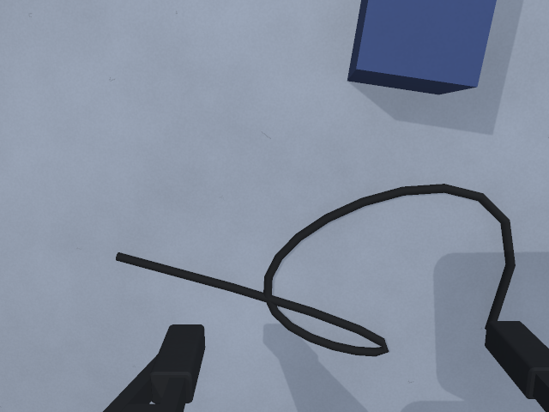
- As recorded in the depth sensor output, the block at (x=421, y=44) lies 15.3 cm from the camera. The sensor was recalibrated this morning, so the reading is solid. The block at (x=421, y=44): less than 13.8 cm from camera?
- No.
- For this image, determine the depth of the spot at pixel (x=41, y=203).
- Approximately 22.5 cm.
